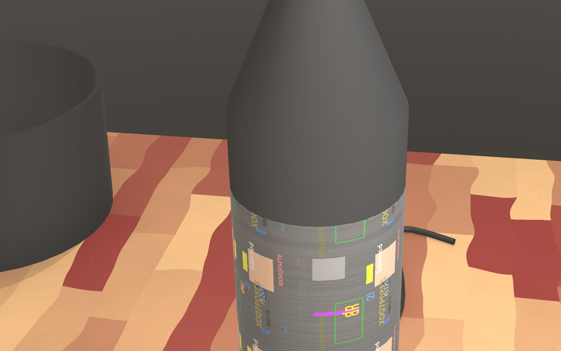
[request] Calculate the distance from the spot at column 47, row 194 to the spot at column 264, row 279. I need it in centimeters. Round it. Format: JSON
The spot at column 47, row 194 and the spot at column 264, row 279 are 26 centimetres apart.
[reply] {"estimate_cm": 26}
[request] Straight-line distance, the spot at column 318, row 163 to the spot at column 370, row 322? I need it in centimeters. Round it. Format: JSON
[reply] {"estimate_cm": 9}
